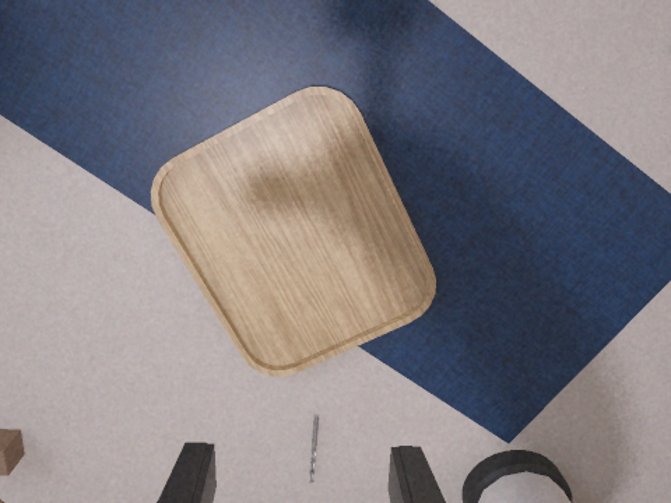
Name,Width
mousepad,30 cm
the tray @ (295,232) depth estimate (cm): 41
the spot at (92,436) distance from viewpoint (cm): 46
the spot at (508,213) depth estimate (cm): 42
